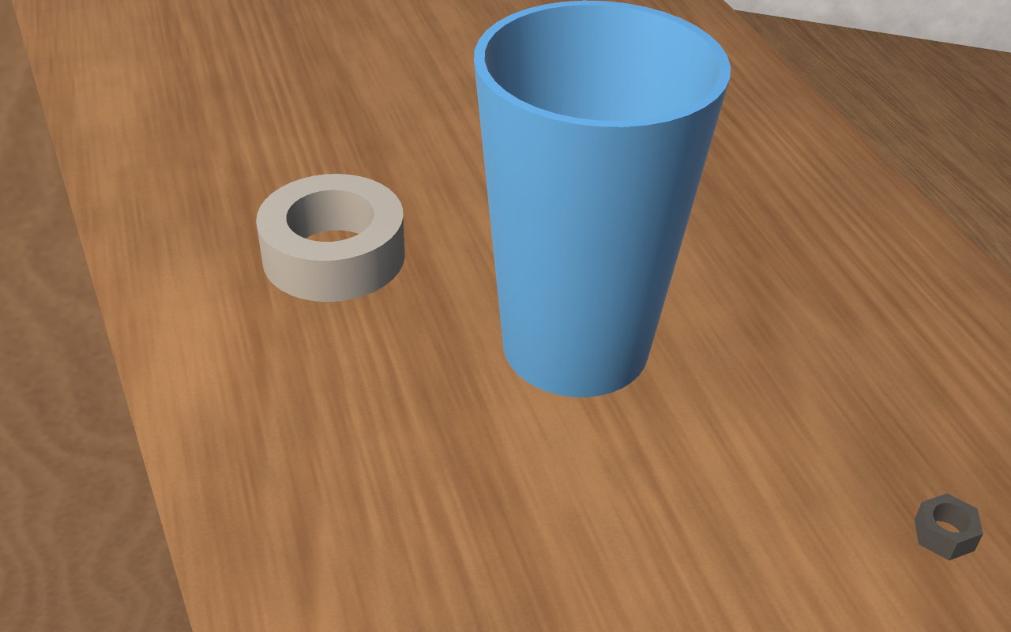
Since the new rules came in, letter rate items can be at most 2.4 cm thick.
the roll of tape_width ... 5.1 cm
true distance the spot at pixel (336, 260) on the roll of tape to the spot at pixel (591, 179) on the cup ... 12.3 cm
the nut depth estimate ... 33.3 cm
